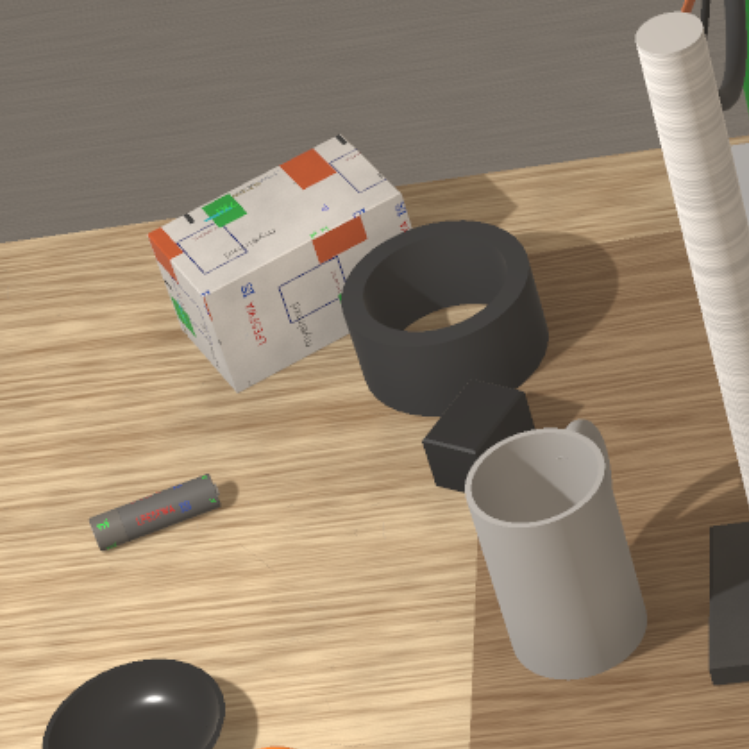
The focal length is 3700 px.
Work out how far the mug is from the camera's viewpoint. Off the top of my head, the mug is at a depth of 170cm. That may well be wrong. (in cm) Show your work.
True size ≈ 11.9 cm
Edge pixels: (525, 431), (586, 676)
Apparent size = √((586 - 525)² + (676 - 431)²) = 252 px
Depth = focal length · true size / apparent size = 3700 · 11.9 / 252 = 174.7 cm
